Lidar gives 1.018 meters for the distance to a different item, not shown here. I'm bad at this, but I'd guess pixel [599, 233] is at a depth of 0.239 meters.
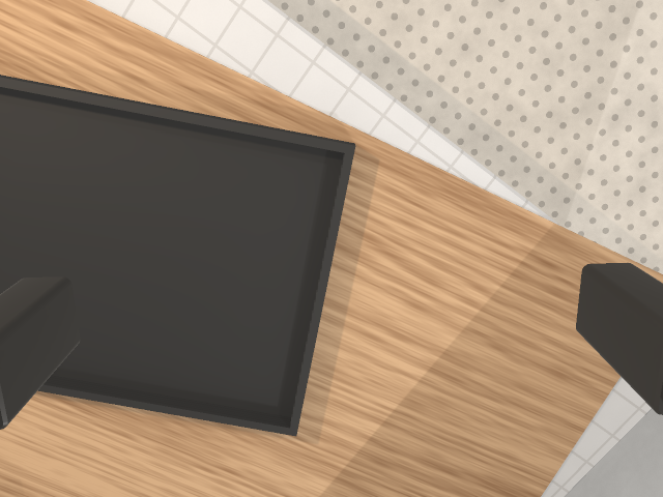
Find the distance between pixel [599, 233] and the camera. The distance between the lens and pixel [599, 233] is 1.077 meters.
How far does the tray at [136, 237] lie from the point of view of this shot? In camera coordinates, the tray at [136, 237] has a depth of 0.365 meters.
